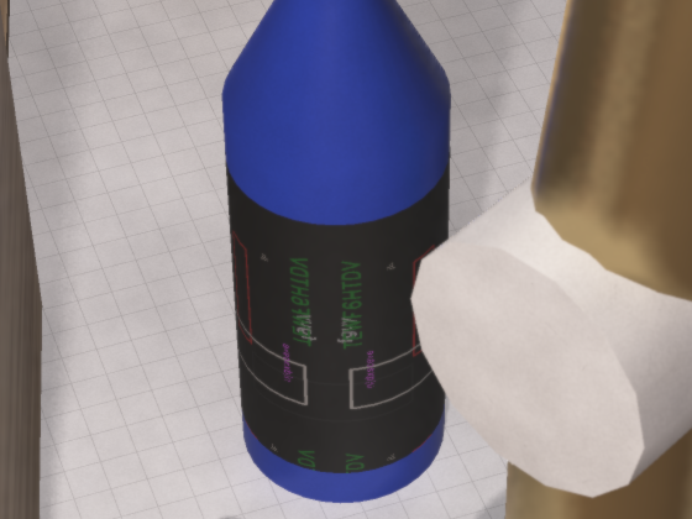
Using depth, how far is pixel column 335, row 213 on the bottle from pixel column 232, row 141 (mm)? Approx. 37 mm.
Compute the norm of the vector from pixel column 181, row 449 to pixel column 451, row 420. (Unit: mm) Approx. 91 mm.
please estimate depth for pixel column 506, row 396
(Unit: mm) Approx. 636 mm.
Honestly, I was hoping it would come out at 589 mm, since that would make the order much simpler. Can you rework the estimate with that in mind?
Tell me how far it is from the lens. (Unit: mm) Approx. 636 mm.
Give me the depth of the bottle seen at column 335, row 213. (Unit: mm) Approx. 744 mm.
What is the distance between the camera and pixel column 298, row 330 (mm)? Approx. 781 mm.
